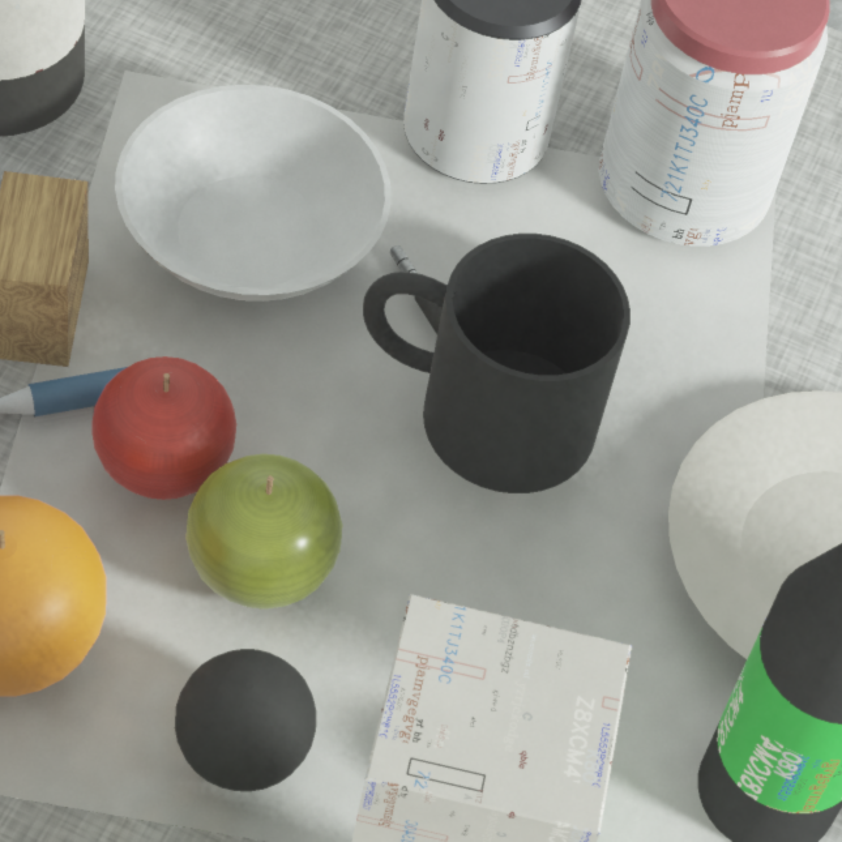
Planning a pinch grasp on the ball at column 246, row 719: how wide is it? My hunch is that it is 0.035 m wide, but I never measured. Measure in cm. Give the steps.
Depth: about 92.5 cm
Edge pixels: (175, 720), (316, 720)
Size in pixels = 316 - 175 = 141 px
Focal length: about 2350 px
Actual size = depth * size in pixels / focal length = 92.5 * 141 / 2350 = 5.5 cm
